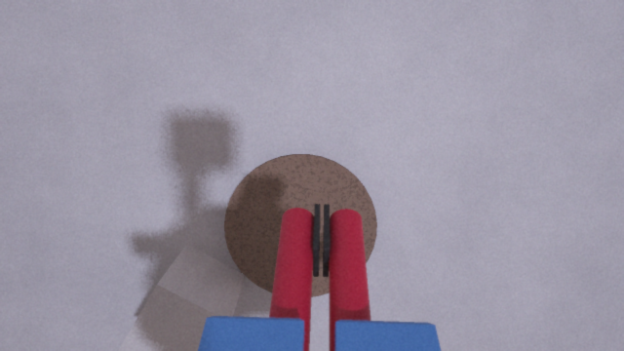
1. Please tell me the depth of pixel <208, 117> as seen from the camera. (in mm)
About 217 millimeters.
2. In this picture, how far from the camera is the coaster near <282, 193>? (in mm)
225 millimeters.
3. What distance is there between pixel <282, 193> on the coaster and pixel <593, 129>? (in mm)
That's roughly 193 millimeters.
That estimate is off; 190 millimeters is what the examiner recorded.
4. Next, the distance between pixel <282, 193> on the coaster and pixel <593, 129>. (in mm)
I get 190 millimeters.
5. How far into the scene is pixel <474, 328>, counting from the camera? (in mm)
252 millimeters.
